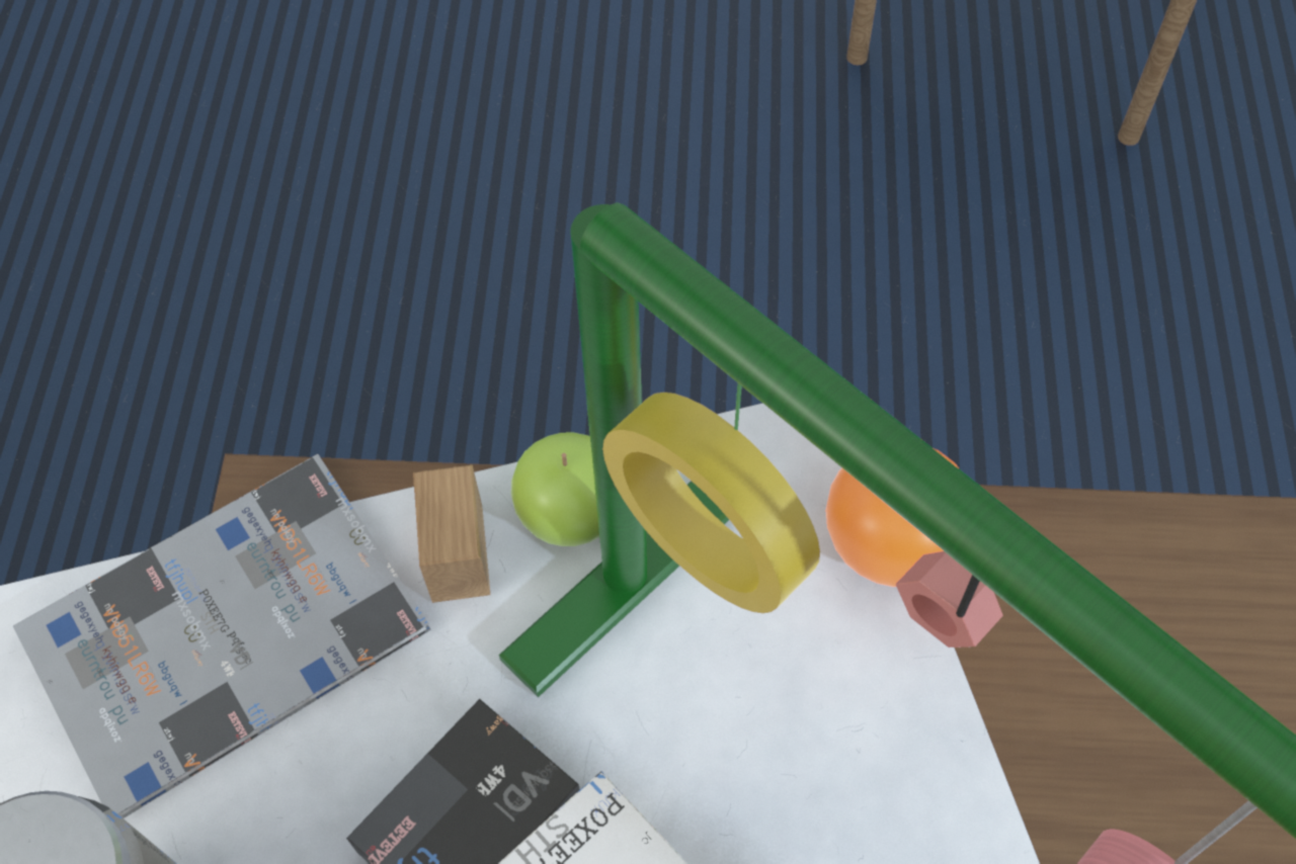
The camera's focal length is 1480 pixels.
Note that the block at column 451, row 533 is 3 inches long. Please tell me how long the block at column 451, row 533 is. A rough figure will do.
3 inches end to end.
